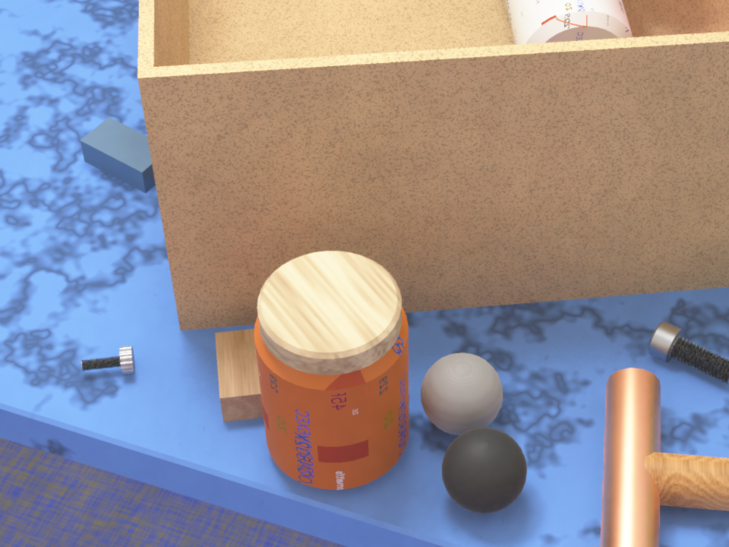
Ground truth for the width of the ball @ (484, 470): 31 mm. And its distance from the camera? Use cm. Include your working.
Actual size = 3.1 cm, as given
Opposite edges: (442, 470), (526, 470)
Apparent size = 526 - 442 = 84 px
Focal length: about 1630 px
Distance = focal length * actual size / apparent size = 1630 * 3.1 / 84 = 60.2 cm
